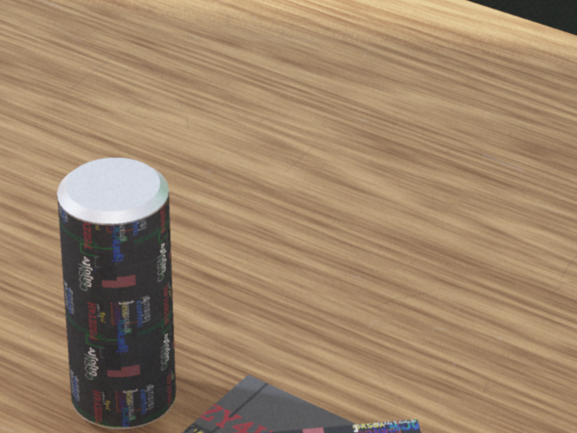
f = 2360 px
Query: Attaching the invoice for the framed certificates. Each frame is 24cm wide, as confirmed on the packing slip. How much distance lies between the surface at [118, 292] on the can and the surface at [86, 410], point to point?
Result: Around 8.2cm
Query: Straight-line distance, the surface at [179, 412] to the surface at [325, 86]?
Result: Around 31.7cm
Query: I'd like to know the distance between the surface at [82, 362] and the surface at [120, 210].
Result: Around 9.5cm
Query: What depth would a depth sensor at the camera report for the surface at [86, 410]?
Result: Around 117.7cm
